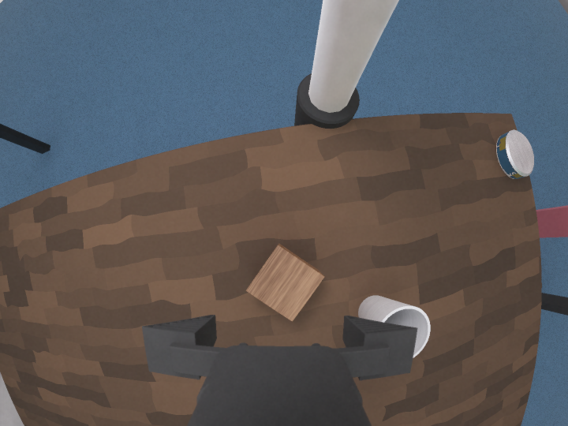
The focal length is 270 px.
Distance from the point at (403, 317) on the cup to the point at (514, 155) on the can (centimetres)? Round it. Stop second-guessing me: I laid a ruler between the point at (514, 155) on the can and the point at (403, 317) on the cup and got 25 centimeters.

25 centimeters

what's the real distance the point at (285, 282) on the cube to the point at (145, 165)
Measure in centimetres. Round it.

20 centimeters

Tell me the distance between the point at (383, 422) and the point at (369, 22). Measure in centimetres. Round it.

39 centimeters

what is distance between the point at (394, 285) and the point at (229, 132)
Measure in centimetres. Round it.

80 centimeters

